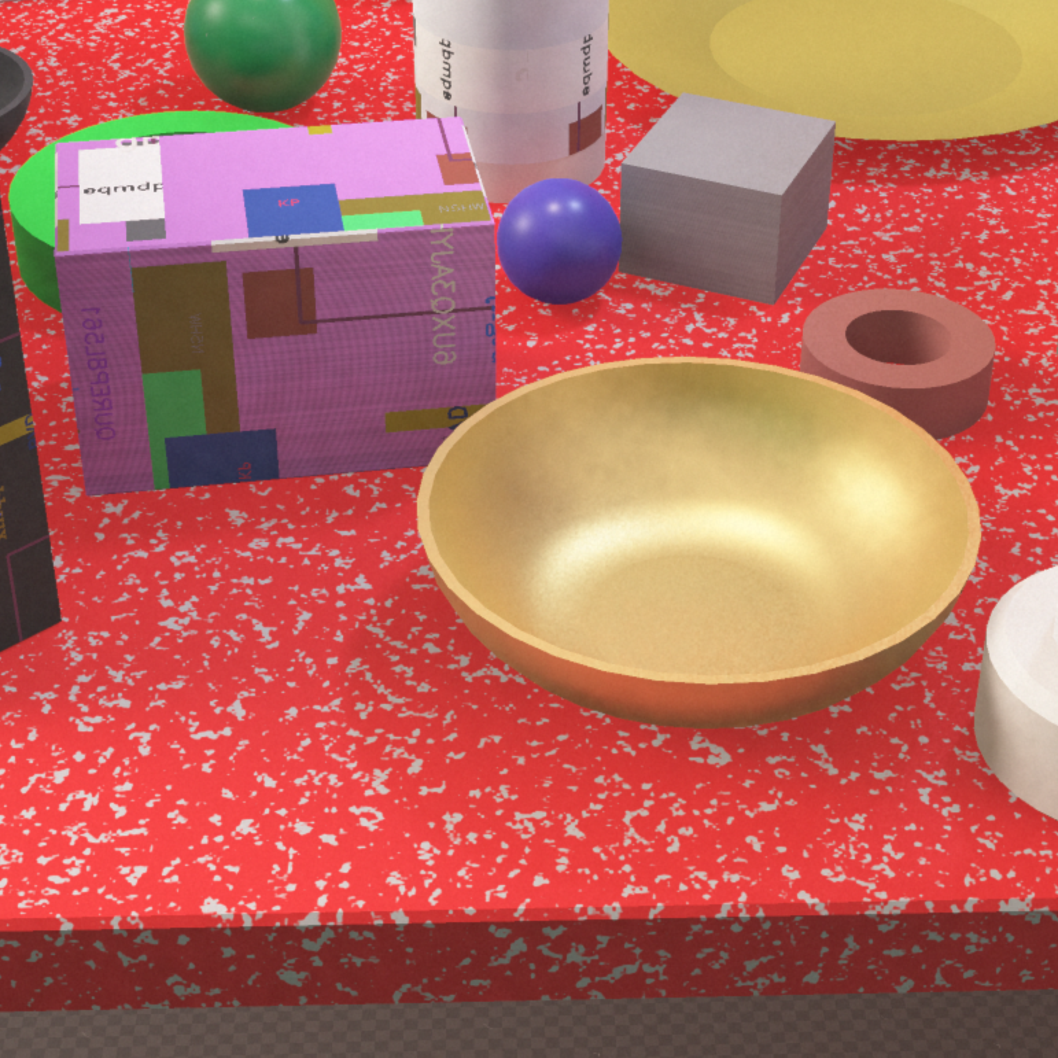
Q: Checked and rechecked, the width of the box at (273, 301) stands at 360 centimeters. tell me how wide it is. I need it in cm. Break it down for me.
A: 360 centimeters can't be right, so I'll go by the picture.
Depth ≈ 63.4 cm
Edges: (63, 320), (494, 291)
Size in the image = √((494 - 63)² + (320 - 291)²) = 432 px
Focal length ≈ 2340 px
True size = depth × size in the image / focal length = 63.4 × 432 / 2340 = 11.7 cm
